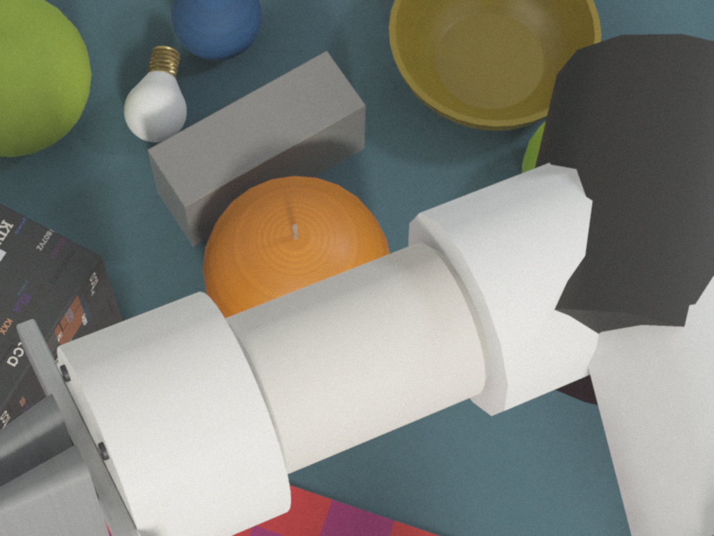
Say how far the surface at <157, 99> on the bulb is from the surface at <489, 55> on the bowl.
Approx. 0.16 m
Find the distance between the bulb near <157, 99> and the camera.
Approx. 0.82 m
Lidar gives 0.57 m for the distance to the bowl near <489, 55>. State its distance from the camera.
0.57 m
